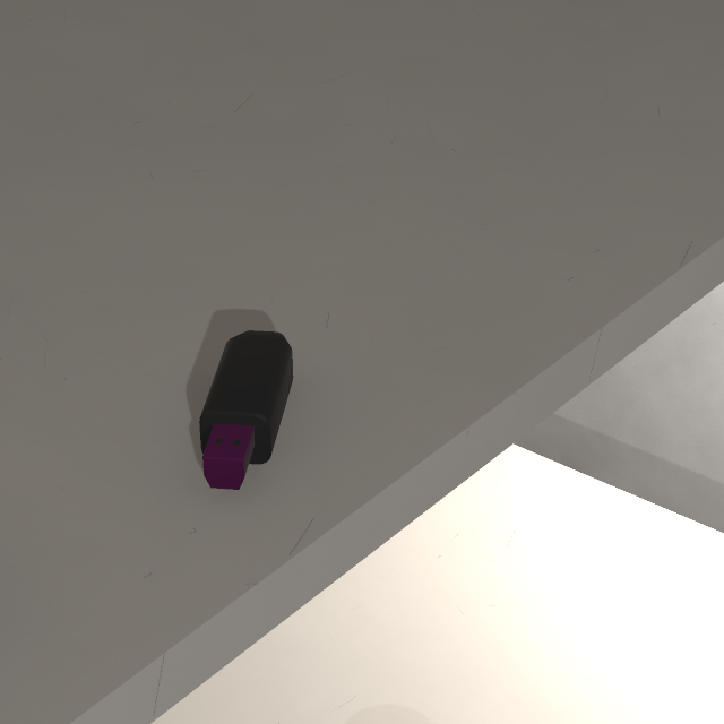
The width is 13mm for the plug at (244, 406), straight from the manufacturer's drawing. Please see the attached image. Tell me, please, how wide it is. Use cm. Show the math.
Real span = 1.3 cm, as given
So the width is 1.3 cm.
